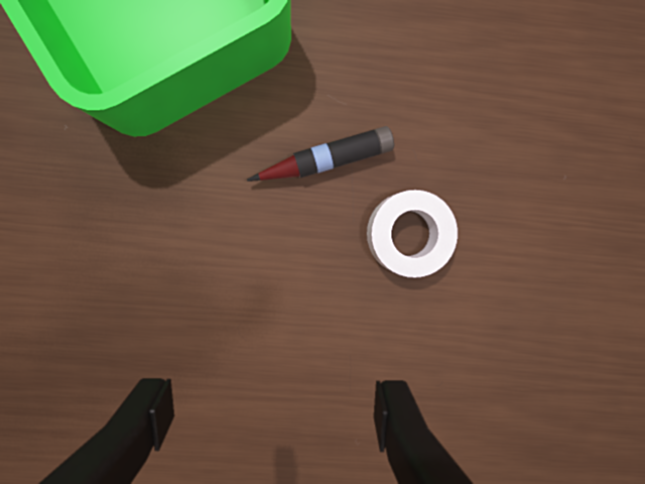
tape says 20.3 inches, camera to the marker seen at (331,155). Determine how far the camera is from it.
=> 20.3 inches
